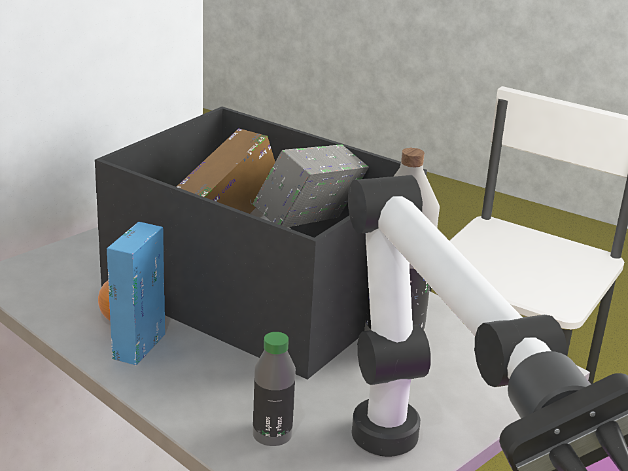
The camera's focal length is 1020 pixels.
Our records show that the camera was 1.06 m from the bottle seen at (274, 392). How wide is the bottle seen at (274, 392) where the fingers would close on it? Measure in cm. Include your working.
Distance from the camera ~ 106.0 cm (your figure)
Opposite edges: (253, 388), (293, 389)
Size in the image = sqrt((293 - 253)**2 + (389 - 388)**2) = 40 px
Physical size = distance from the camera * size in the image / focal length = 106.0 * 40 / 1020 = 4.2 cm
